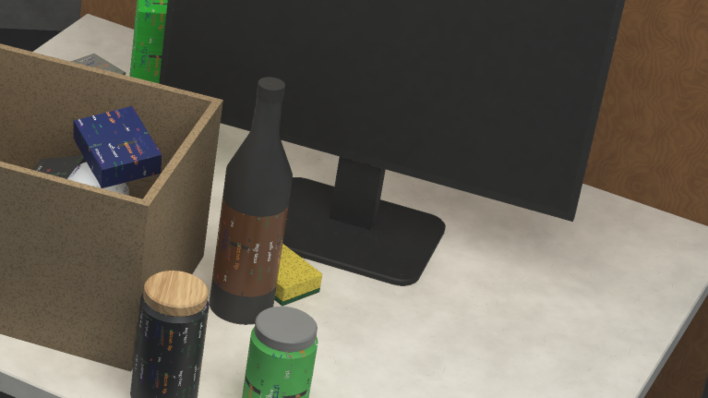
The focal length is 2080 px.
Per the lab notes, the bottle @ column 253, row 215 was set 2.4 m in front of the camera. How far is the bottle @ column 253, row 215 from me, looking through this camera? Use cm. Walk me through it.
Depth ≈ 240.0 cm (as stated)
So the depth is 240.0 cm.
